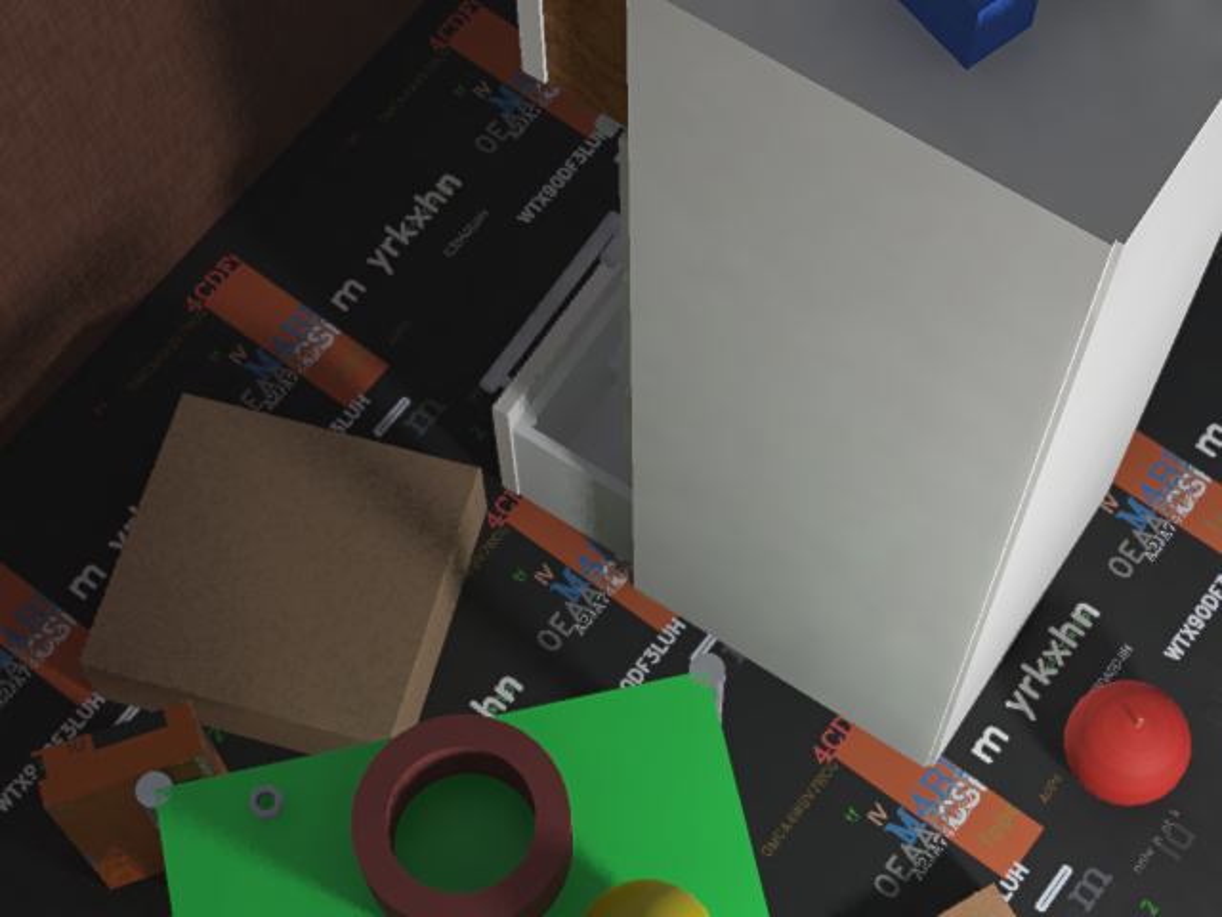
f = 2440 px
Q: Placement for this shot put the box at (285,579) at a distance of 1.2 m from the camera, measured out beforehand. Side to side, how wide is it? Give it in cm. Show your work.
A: Depth ≈ 120.0 cm (as stated)
Edge pixels: (127, 538), (448, 625)
Span in the image = √((448 - 127)² + (625 - 538)²) = 333 px
Real span = depth × span in the image / focal length = 120.0 × 333 / 2440 = 16.4 cm
